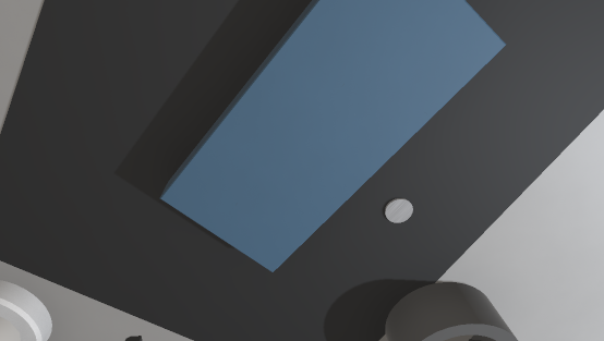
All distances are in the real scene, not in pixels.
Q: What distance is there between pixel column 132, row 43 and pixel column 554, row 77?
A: 287 mm
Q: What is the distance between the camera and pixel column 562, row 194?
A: 332 mm
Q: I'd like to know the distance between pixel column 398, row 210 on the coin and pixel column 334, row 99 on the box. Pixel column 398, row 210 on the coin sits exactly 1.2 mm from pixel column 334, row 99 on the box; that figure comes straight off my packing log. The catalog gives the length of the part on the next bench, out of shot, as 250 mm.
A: I think there's been a mix-up: it looks like 117 mm, not 1.2 mm.
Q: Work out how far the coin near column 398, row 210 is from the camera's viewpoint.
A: 323 mm
